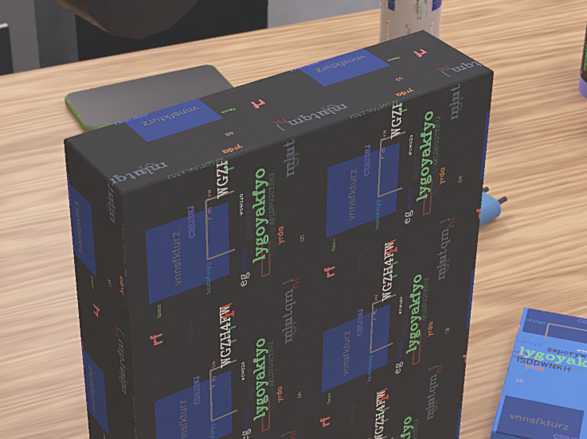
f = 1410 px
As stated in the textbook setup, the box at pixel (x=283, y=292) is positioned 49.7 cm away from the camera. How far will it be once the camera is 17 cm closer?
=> 32.7 cm
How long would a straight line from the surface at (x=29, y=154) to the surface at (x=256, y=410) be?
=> About 39.1 cm
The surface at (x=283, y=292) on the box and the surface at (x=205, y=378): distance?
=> About 4.1 cm
